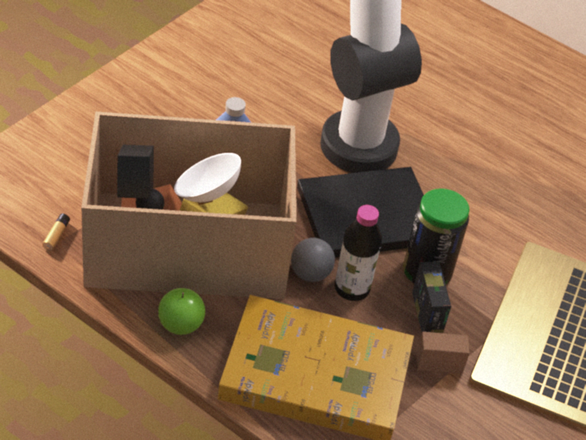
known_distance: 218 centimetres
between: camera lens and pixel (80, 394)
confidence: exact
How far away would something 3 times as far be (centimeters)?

Going by the figure you gave, it's 654 centimetres.

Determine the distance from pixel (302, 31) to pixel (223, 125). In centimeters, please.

I get 45 centimetres.

